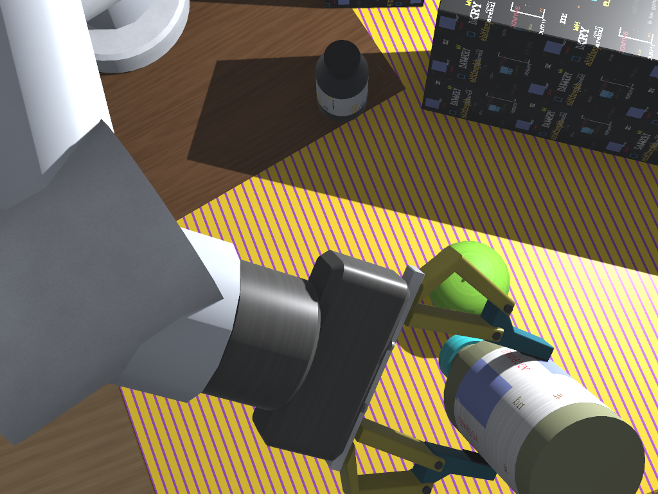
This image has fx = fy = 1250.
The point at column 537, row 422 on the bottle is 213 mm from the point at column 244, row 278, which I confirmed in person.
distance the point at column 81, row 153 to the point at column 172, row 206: 766 mm
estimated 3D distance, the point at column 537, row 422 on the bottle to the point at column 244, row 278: 213 mm
